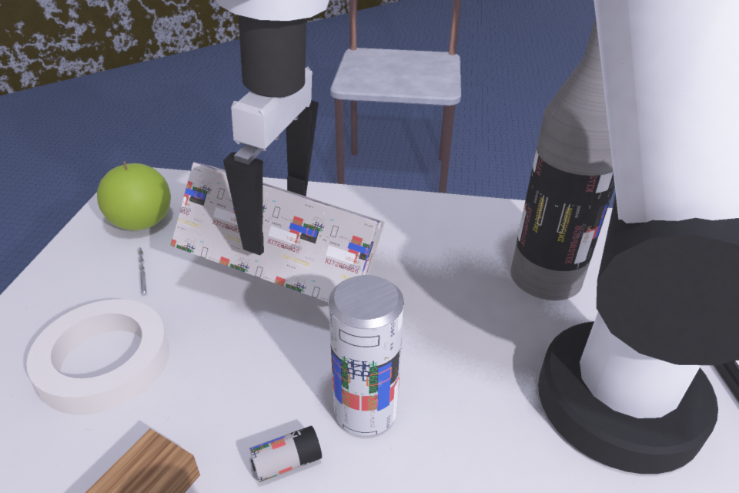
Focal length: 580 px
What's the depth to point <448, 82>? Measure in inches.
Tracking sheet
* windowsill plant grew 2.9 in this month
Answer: 78 in
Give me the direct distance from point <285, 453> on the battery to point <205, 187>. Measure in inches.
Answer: 10.2 in
